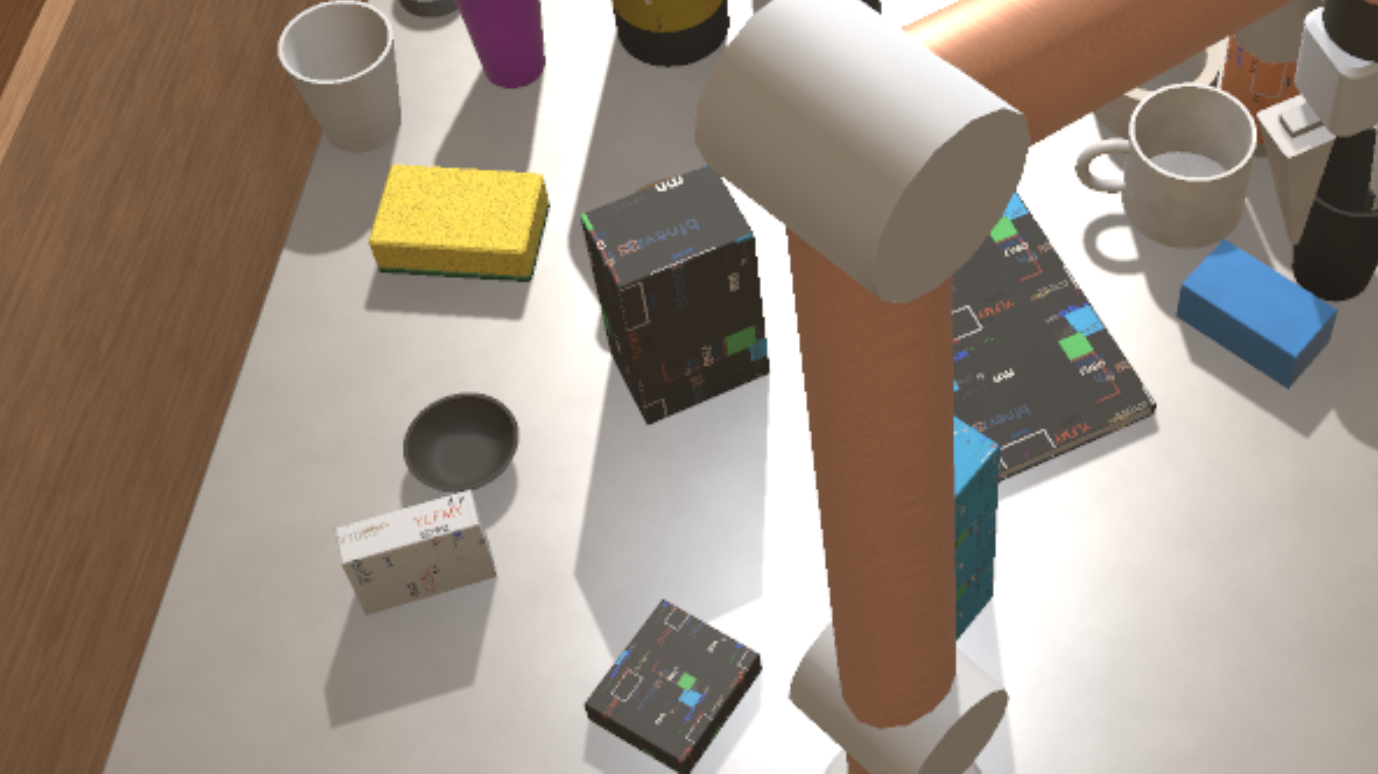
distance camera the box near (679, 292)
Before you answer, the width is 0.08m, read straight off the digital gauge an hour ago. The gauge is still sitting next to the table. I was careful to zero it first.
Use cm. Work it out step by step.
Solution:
Actual span = 8.0 cm, as given
Edge pixels: (604, 323), (756, 264)
Apparent span = sqrt((756 - 604)^2 + (323 - 264)^2) = 163 px
Focal length: about 2090 px
Distance = focal length * actual span / apparent span = 2090 * 8.0 / 163 = 102.6 cm
